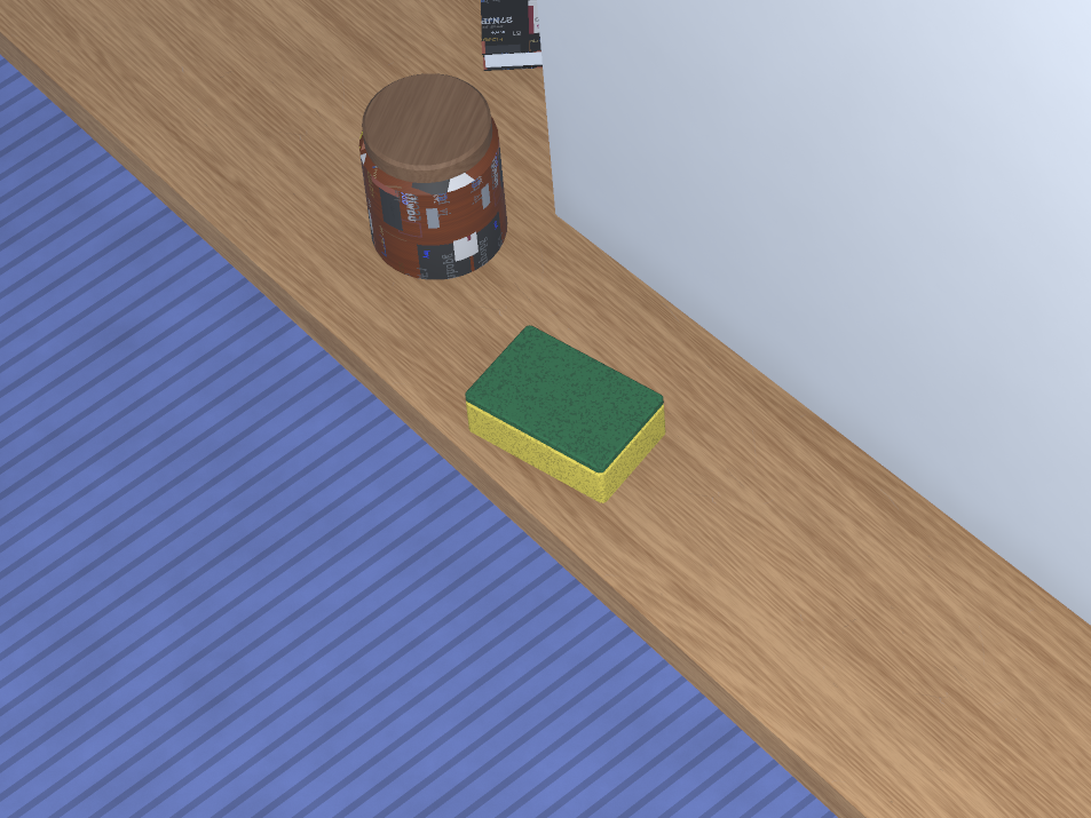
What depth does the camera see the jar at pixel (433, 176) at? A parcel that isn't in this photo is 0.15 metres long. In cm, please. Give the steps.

Real size ≈ 12.2 cm
Opposite edges: (420, 75), (446, 278)
Apparent size = sqrt((446 - 420)^2 + (278 - 75)^2) = 205 px
Focal length ≈ 4420 px
Distance = focal length * real size / apparent size = 4420 * 12.2 / 205 = 263.0 cm
